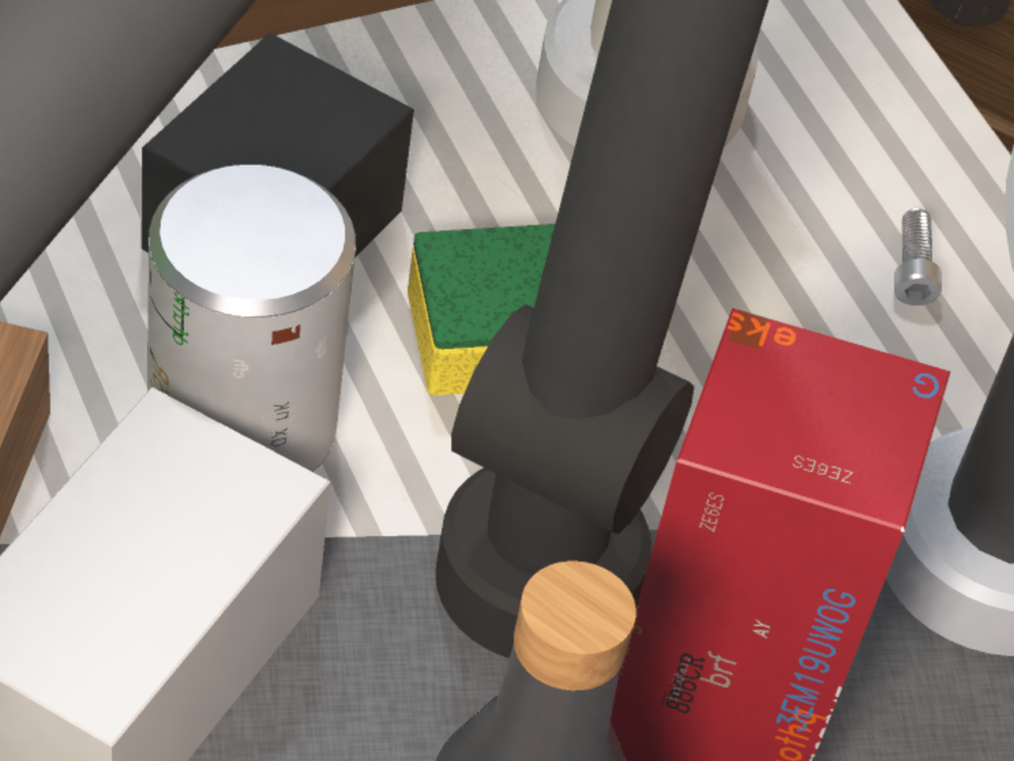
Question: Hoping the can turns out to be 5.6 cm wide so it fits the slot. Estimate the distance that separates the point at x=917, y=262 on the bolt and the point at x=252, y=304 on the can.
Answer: 30.7 cm

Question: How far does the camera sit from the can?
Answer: 91.5 cm

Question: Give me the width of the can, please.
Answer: 7.1 cm

